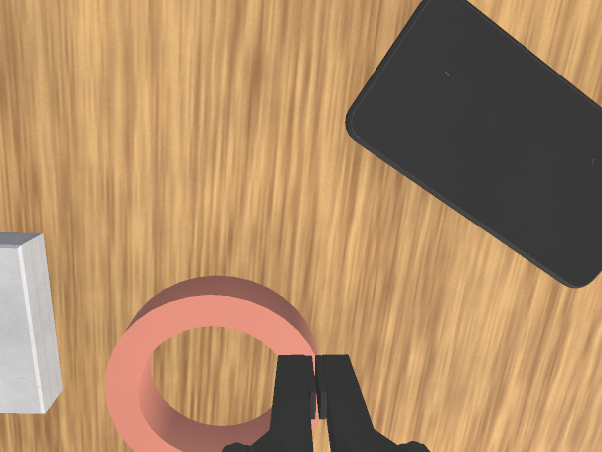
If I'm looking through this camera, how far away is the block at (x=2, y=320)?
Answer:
20.2 centimetres
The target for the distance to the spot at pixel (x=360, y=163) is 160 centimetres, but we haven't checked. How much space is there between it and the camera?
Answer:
21.4 centimetres
